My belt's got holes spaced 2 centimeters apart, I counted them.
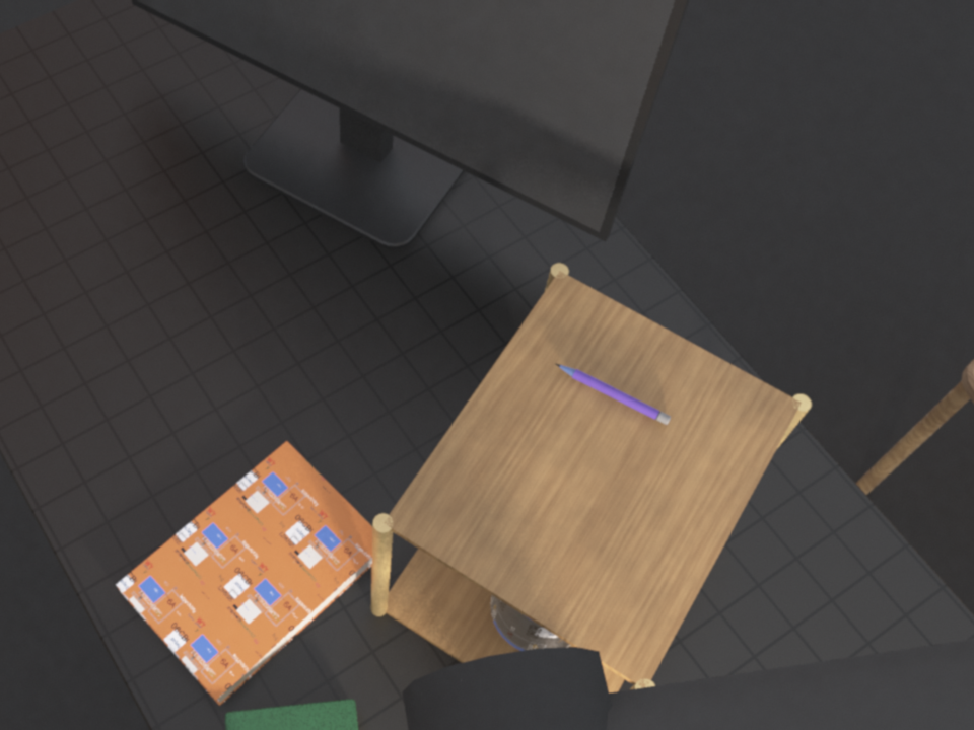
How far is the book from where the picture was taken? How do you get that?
Actual size ≈ 20.7 cm
Edge pixels: (168, 644), (339, 494)
Size in the image = √((339 − 168)² + (644 − 494)²) = 227 px
Focal length ≈ 1140 px
Distance = focal length × actual size / size in the image = 1140 × 20.7 / 227 = 104.0 cm
